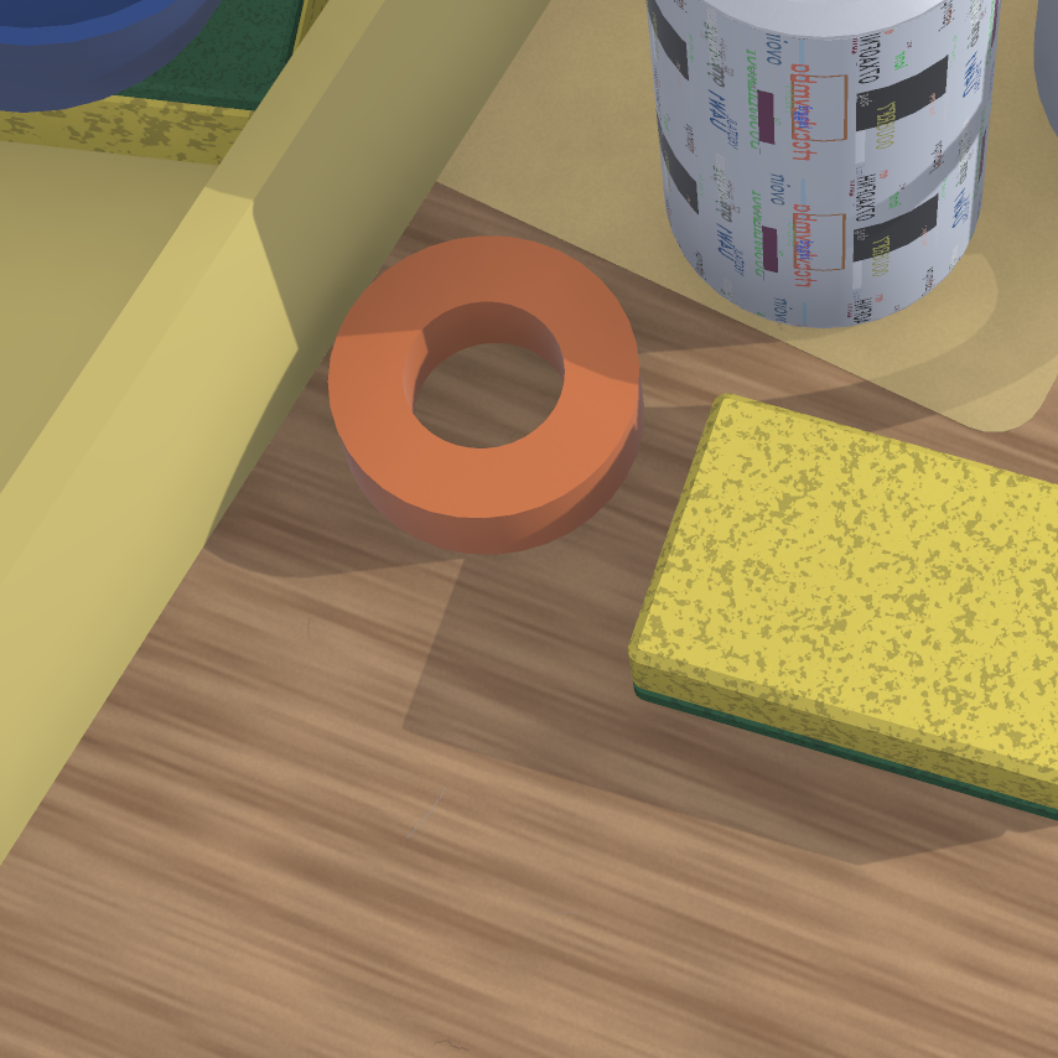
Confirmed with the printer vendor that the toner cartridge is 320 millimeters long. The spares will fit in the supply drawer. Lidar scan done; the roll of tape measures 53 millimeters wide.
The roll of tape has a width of 53 millimeters.
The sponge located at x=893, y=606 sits 537 millimeters from the camera.
